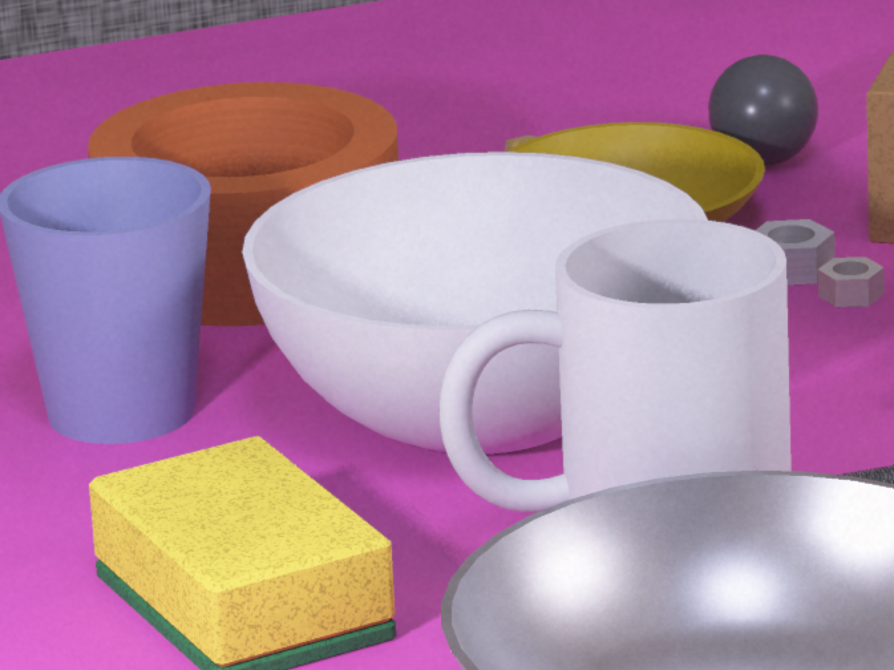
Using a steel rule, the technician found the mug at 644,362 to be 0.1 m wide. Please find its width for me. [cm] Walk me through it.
Real size ≈ 10.0 cm (given)
Answer: 10.0 cm
